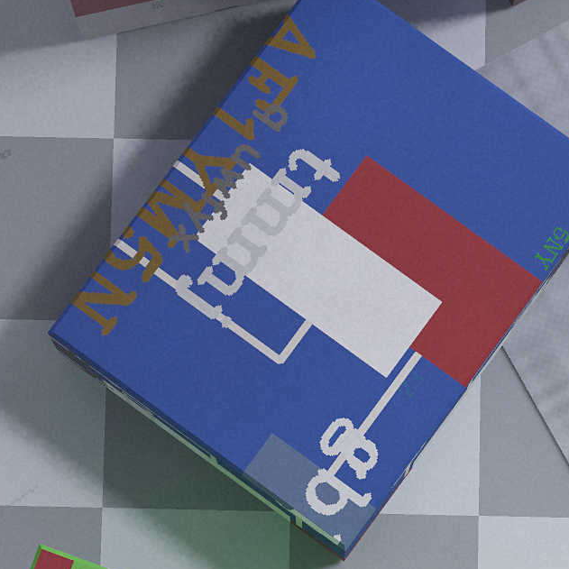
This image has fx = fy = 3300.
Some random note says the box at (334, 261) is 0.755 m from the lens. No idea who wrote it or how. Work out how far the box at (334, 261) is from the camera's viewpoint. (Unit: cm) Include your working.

Physical size ≈ 7.3 cm
Edge pixels: (184, 149), (484, 369)
Apparent size = √((484 - 184)² + (369 - 149)²) = 372 px
Depth = focal length · physical size / apparent size = 3300 · 7.3 / 372 = 64.8 cm
